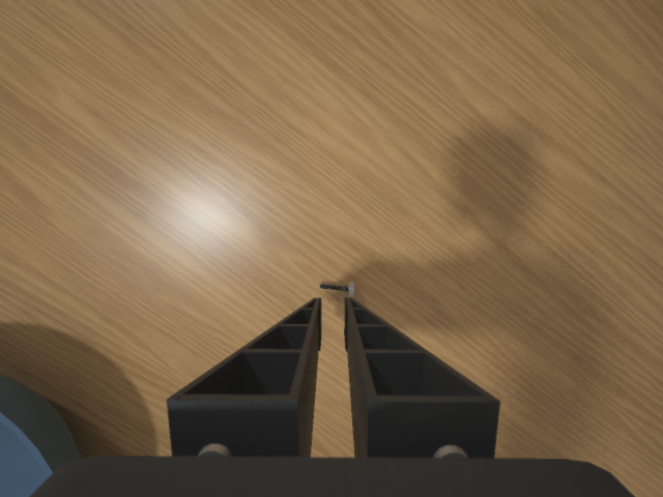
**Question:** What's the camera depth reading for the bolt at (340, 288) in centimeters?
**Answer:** approximately 14.2 centimeters

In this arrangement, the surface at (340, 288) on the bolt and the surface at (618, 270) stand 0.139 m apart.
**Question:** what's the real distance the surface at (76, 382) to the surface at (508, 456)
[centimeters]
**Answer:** approximately 23.5 centimeters

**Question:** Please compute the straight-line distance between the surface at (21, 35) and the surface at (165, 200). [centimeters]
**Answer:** approximately 9 centimeters

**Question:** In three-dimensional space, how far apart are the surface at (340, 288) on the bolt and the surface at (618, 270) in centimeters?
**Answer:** 13.9 centimeters

